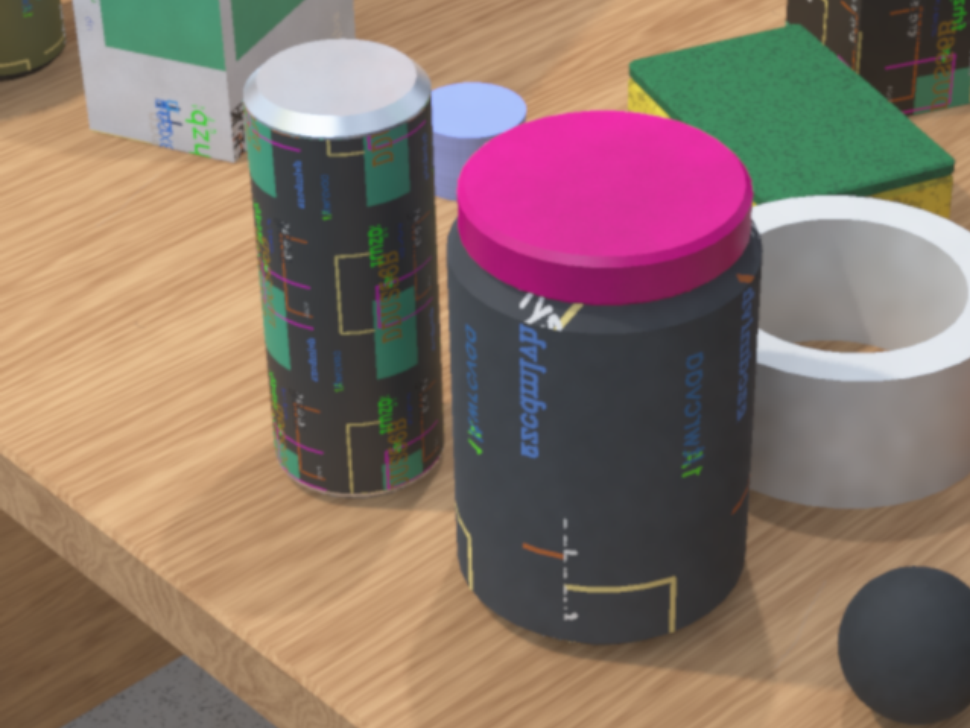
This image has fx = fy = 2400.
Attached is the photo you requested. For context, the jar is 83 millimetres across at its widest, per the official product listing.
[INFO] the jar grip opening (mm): 83
